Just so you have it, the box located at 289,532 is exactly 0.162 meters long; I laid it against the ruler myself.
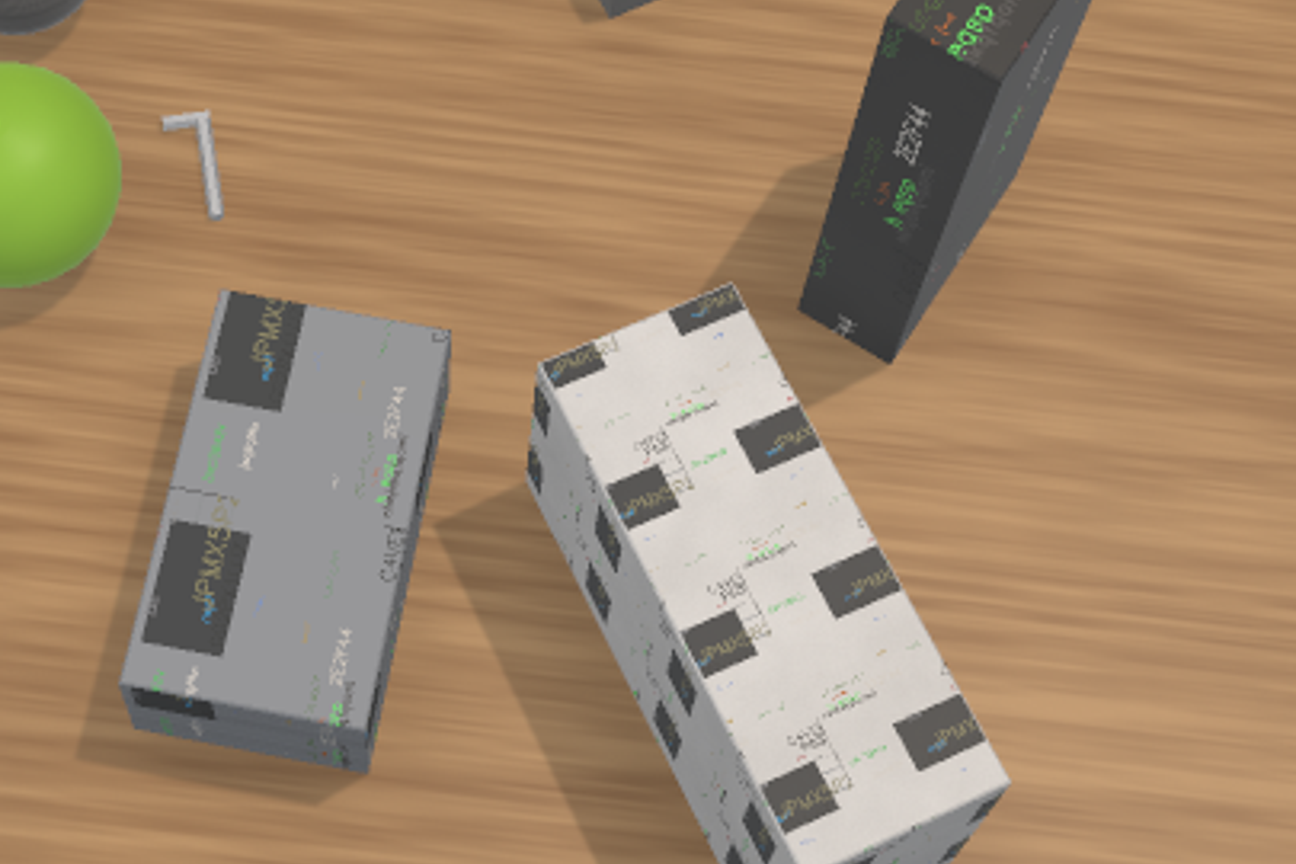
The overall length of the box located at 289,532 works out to 0.162 meters.
